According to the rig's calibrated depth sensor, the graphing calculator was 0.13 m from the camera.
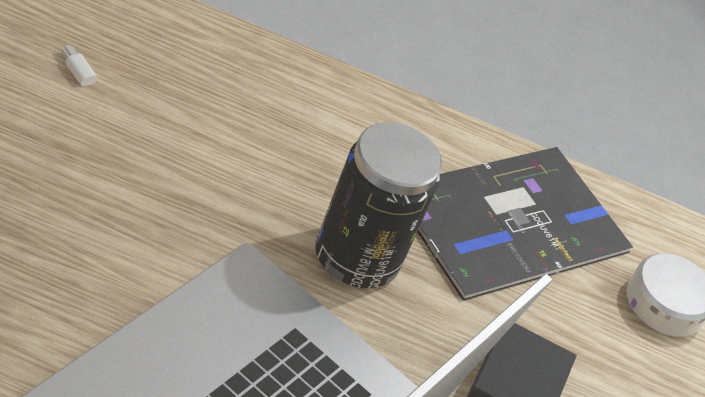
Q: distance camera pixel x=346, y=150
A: 1.49 m
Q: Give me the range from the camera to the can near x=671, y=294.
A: 1.42 m
